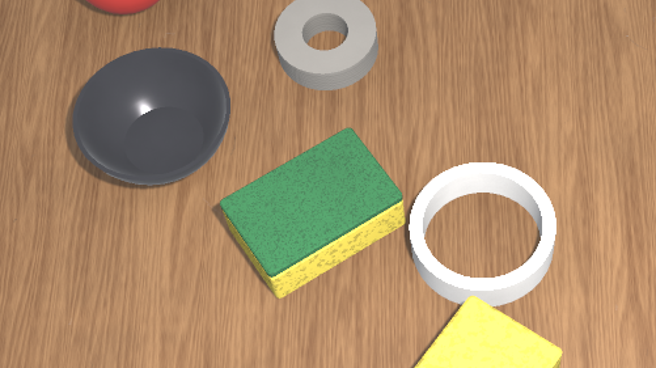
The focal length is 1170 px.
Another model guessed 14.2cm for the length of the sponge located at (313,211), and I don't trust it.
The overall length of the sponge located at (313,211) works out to 10.2cm.
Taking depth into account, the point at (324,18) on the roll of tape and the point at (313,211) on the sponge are 17cm apart.
